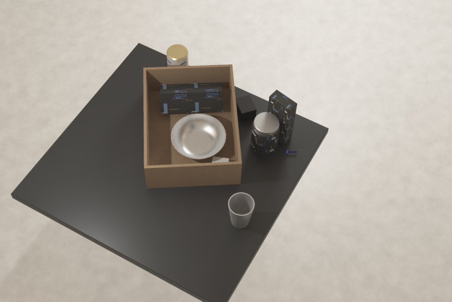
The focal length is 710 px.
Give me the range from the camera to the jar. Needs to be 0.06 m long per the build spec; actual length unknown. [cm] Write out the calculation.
Real size ≈ 14.5 cm
Edges: (263, 154), (267, 112)
Size in the image = √((267 − 263)² + (154 − 112)²) = 42 px
Depth = focal length × real size / size in the image = 710 × 14.5 / 42 = 245.1 cm
